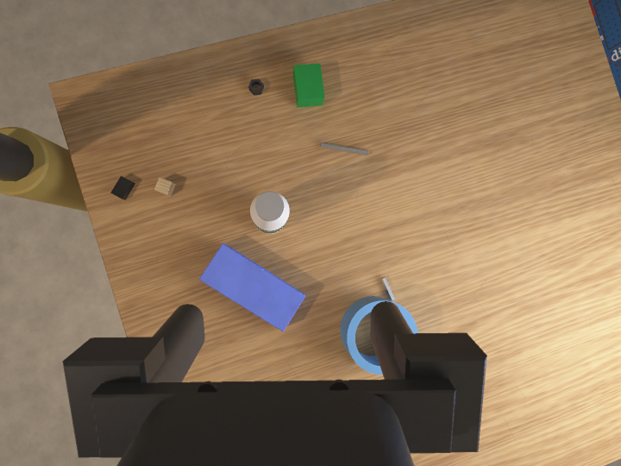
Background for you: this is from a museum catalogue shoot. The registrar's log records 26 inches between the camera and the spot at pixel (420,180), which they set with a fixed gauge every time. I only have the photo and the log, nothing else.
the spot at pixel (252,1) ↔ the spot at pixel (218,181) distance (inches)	46
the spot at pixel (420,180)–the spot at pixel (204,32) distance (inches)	47
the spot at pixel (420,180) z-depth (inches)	26
